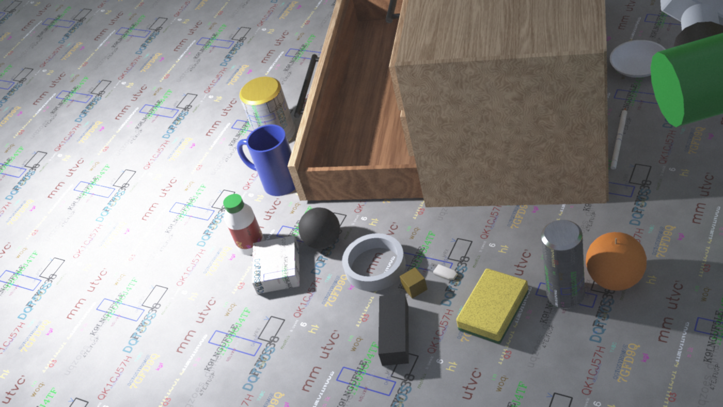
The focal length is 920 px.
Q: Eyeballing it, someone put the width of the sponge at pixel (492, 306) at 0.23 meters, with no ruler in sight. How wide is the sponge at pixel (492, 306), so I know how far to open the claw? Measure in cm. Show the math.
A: Distance ≈ 128.7 cm
Endpoints: (471, 293), (514, 317)
Size in pixels = √((514 - 471)² + (317 - 293)²) = 49 px
Actual size = distance · size in pixels / focal length = 128.7 · 49 / 920 = 6.9 cm
